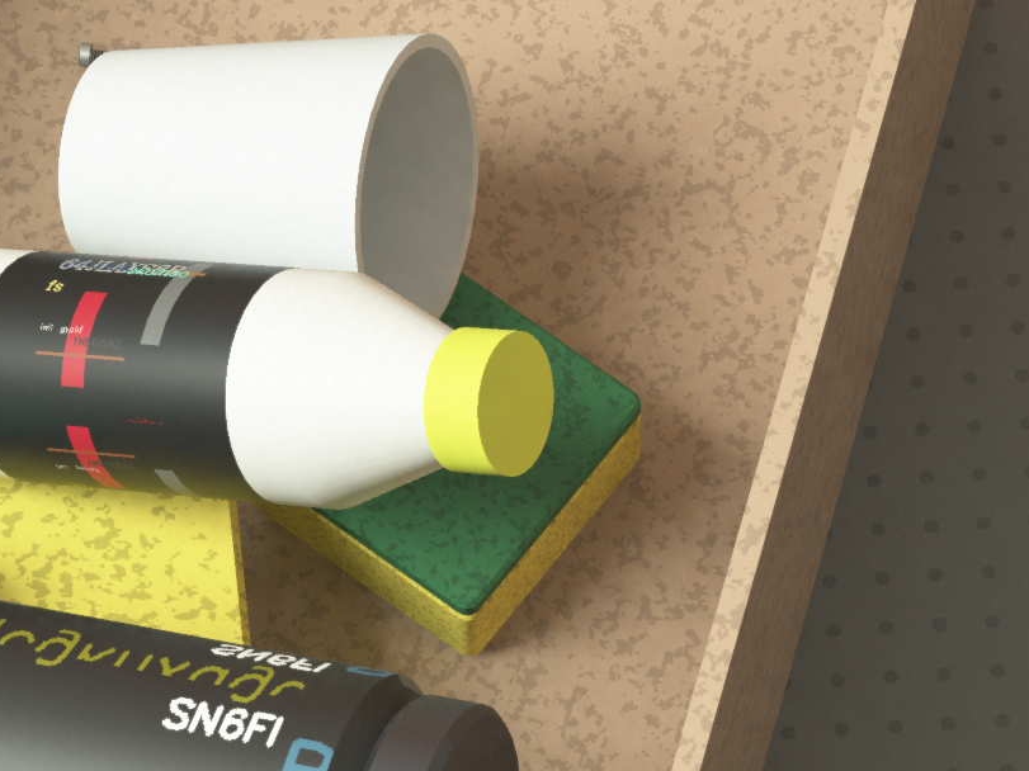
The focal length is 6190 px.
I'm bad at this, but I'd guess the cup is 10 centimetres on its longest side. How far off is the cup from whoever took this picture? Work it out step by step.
Actual size ≈ 9.4 cm
Edge pixels: (69, 109), (477, 184)
Size in pixels = √((477 − 69)² + (184 − 109)²) = 415 px
Depth = focal length × actual size ÷ size in pixels = 6190 × 9.4 ÷ 415 = 140.2 cm
